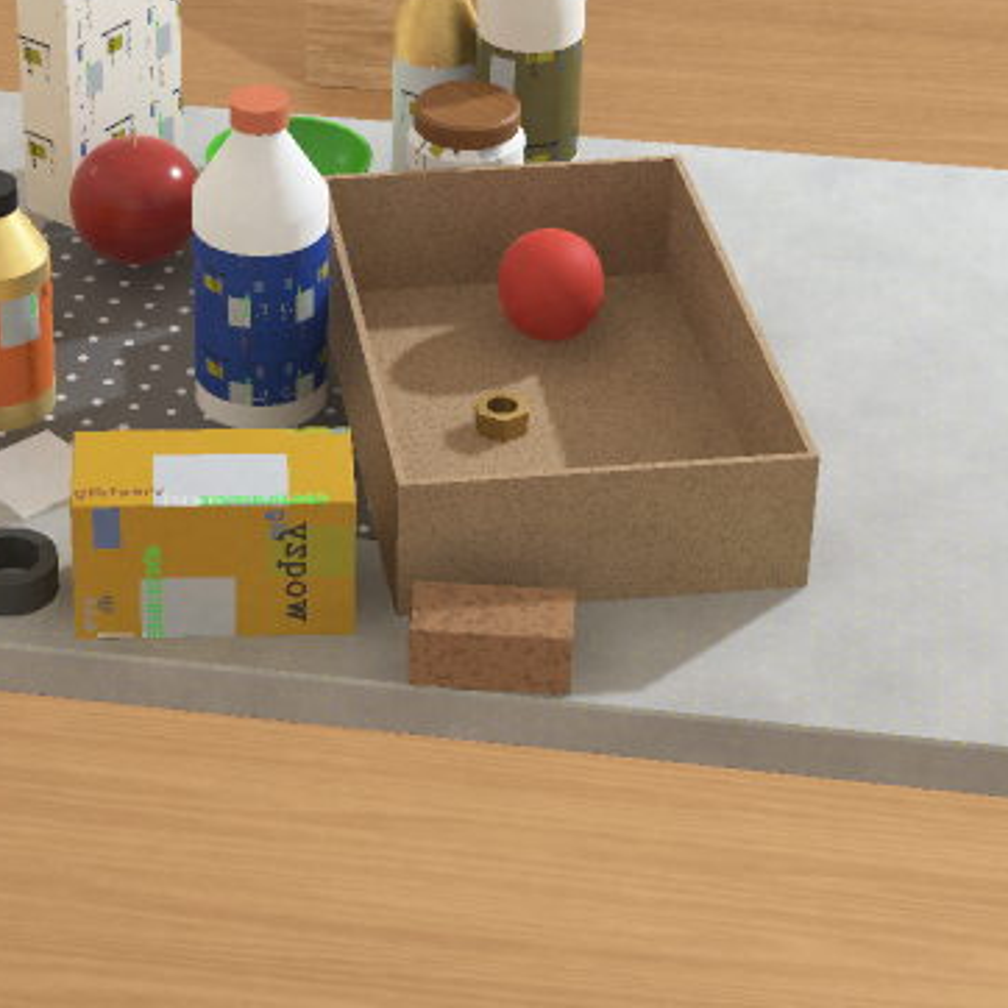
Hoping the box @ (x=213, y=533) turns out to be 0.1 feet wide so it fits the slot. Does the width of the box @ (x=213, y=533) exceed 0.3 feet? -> yes
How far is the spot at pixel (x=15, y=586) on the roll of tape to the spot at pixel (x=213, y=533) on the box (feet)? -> Around 0.3 feet, point to point.
